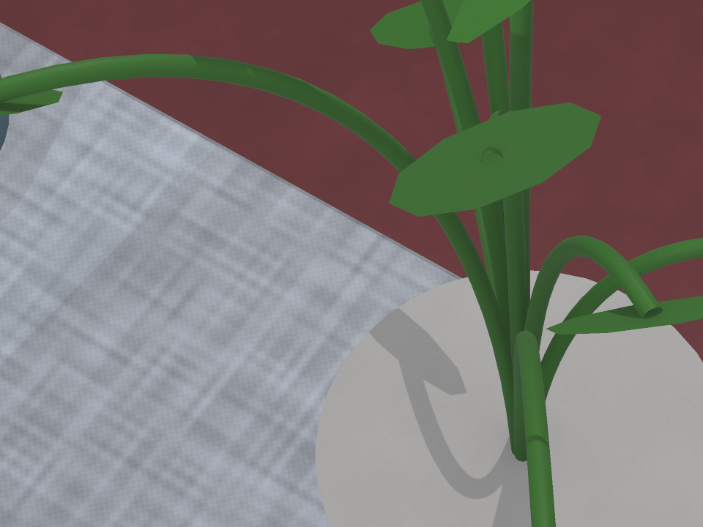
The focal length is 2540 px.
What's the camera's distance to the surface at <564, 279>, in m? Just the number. 0.629
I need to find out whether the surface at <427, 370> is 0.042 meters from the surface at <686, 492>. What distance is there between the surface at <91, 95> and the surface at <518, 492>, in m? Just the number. 0.238
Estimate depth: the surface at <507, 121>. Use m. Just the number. 0.424
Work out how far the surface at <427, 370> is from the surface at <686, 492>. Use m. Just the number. 0.07
